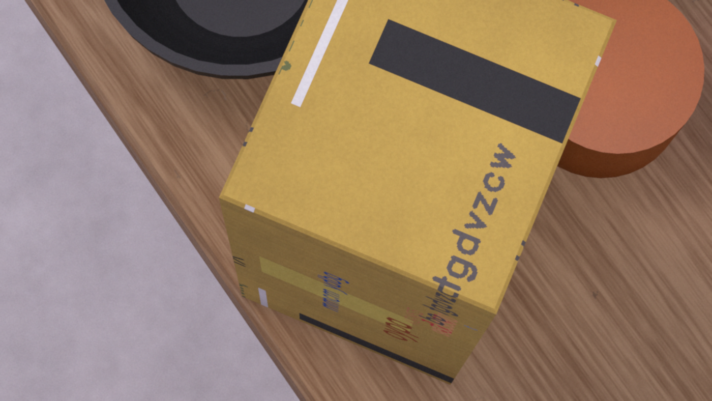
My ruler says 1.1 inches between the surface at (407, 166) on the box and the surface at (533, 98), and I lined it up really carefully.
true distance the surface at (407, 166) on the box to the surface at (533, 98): 1.1 inches.
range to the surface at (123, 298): 45.6 inches.
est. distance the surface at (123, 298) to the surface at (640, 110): 30 inches.
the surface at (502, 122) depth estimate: 13.4 inches.
